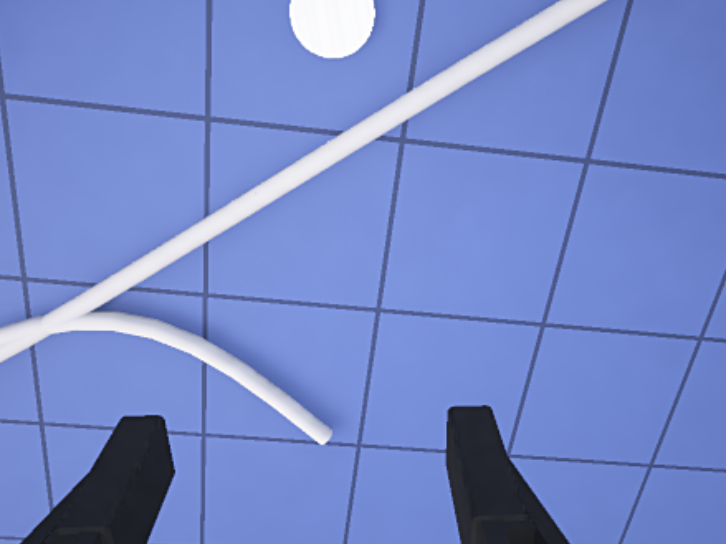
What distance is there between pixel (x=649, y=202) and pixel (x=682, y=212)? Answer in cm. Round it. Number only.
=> 1
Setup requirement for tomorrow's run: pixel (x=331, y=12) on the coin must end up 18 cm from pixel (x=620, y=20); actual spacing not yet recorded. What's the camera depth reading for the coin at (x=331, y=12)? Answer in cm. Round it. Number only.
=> 15
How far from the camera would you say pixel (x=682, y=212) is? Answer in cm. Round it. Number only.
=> 17
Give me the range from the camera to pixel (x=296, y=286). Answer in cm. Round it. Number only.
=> 18
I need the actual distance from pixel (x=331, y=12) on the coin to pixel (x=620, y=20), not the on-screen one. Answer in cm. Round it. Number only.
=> 8
